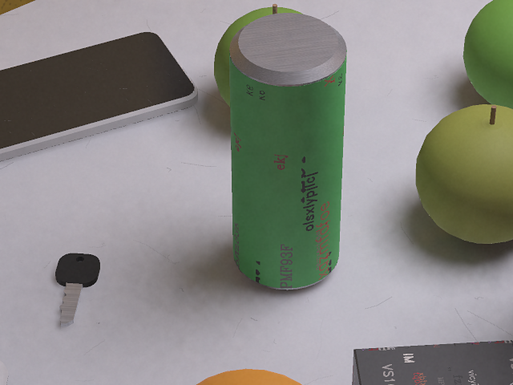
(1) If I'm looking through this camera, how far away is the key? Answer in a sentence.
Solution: The camera sees the key at a depth of 83 cm.
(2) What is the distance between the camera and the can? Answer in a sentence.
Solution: In camera coordinates, the can has a depth of 76.5 cm.
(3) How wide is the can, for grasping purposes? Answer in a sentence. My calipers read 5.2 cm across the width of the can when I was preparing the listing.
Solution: For the can, the width is 5.2 cm.
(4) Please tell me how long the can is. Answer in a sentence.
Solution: The span of the can along its longest direction is 13.8 cm.
